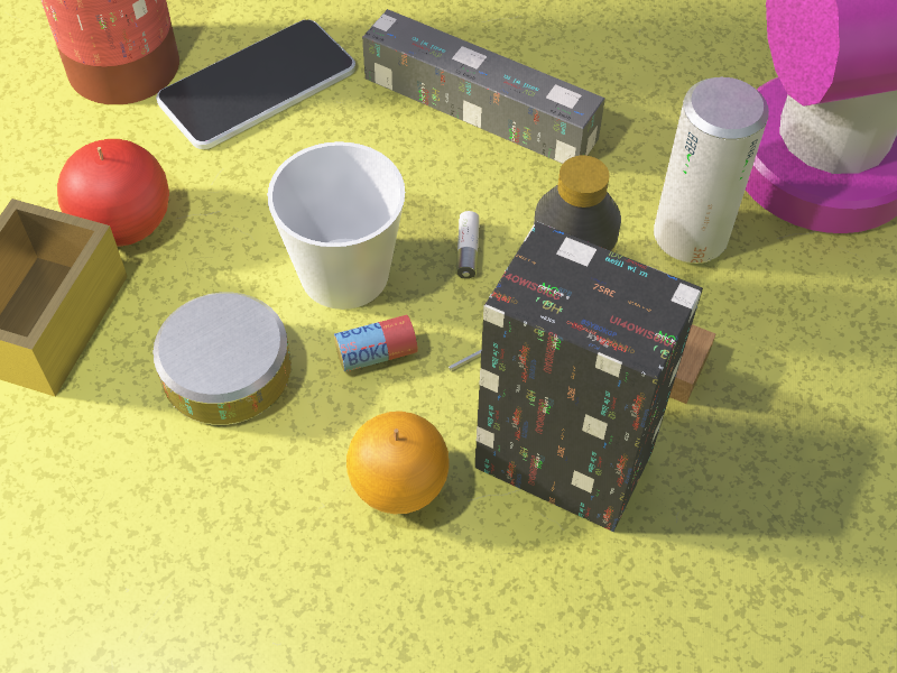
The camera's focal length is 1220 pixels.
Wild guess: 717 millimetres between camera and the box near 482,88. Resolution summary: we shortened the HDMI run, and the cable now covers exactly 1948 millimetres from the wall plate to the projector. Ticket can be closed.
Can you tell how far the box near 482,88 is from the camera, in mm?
891 millimetres.
